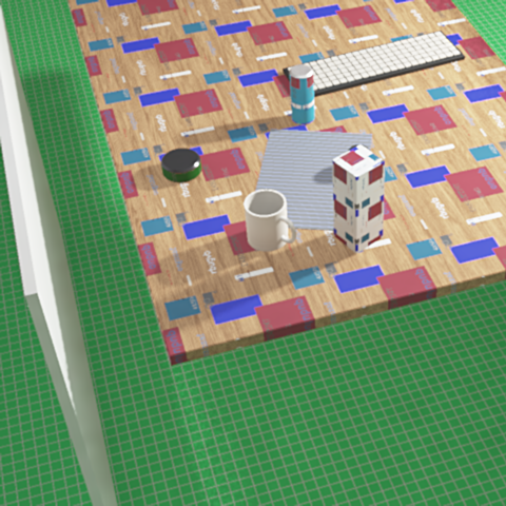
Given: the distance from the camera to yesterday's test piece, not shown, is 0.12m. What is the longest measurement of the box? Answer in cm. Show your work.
Depth ≈ 194.6 cm
Opposite edges: (358, 146), (358, 251)
Size in pixels = 251 - 146 = 105 px
Focal length ≈ 1000 px
True size = depth · size in pixels / focal length = 194.6 · 105 / 1000 = 20.4 cm
